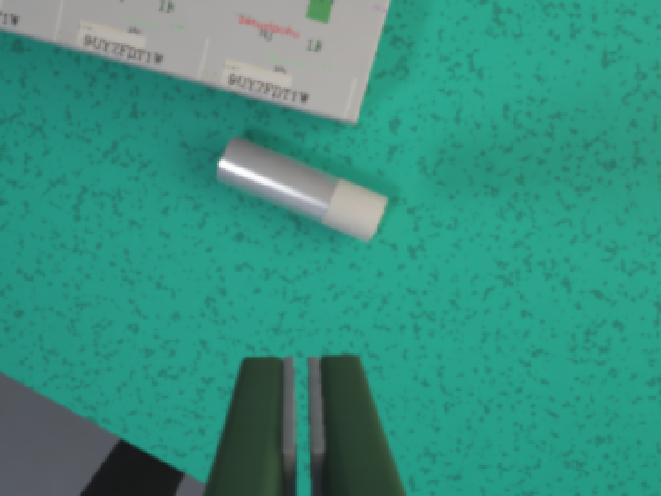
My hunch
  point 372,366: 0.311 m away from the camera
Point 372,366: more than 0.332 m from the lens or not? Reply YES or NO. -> NO
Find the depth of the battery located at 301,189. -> 0.23 m
